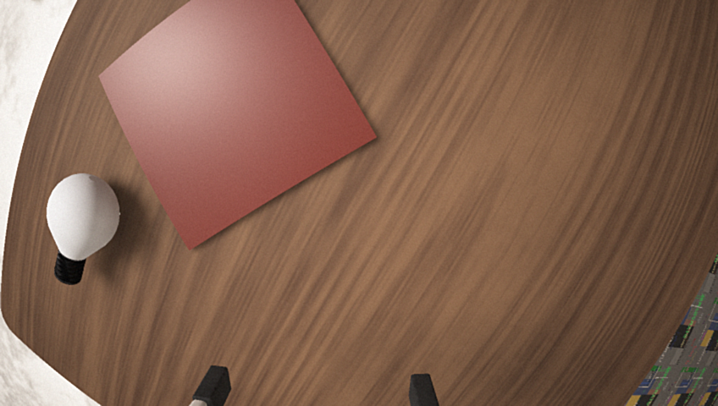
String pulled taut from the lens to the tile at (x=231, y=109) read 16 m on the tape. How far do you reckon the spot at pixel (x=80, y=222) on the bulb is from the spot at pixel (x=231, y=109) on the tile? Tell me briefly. roughly 8.6 cm
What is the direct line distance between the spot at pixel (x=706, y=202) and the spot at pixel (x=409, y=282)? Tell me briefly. I get 20.6 cm.
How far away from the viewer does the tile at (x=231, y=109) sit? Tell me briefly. That 16 m doesn't fit this picture. I'd estimate 15.6 cm.
